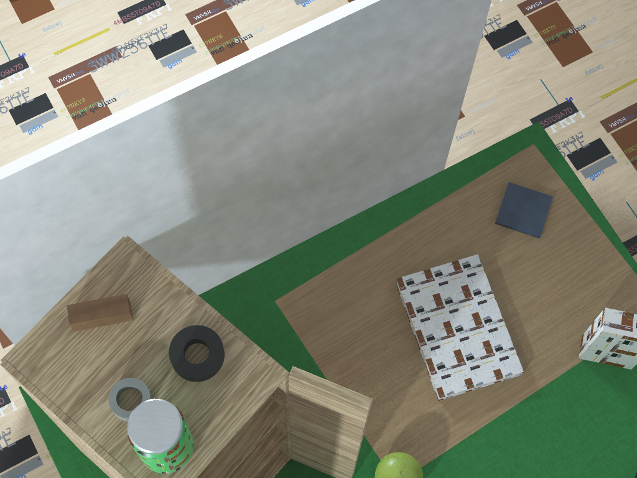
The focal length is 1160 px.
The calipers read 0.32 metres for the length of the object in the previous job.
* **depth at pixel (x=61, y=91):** 3 metres
